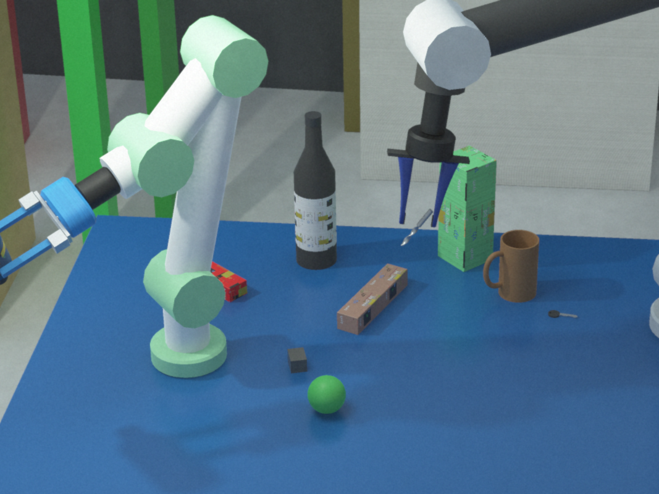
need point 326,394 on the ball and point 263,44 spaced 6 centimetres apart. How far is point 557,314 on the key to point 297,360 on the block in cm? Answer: around 48 centimetres
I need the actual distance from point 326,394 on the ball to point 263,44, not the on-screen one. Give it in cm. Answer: around 300 centimetres
